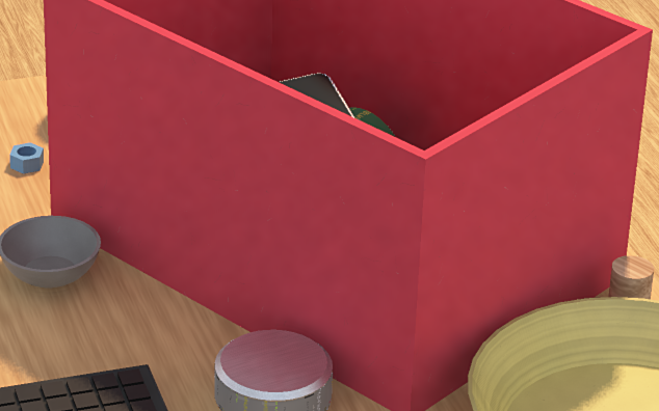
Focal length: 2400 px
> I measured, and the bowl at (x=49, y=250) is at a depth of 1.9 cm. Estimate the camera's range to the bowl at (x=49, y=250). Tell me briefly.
That 1.9 cm doesn't fit this picture. I'd estimate 1.89 m.
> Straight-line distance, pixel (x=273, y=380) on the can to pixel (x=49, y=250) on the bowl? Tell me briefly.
Roughly 0.27 m in a straight line.
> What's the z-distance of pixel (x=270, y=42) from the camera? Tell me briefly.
Looks like 2.06 m.
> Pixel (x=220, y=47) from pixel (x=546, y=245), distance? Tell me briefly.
Looks like 0.37 m.
